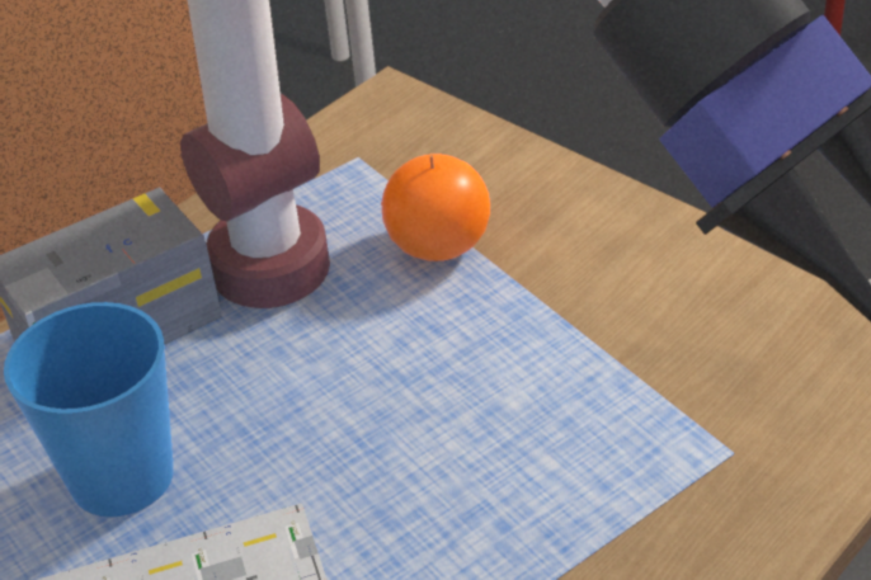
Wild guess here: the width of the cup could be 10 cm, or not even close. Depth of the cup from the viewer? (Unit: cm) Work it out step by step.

True size: about 8.0 cm
Edge pixels: (25, 415), (168, 404)
Apparent size = sqrt((168 - 25)^2 + (415 - 404)^2) = 143 px
Focal length: about 1510 px
Depth = focal length * true size / apparent size = 1510 * 8.0 / 143 = 84.5 cm
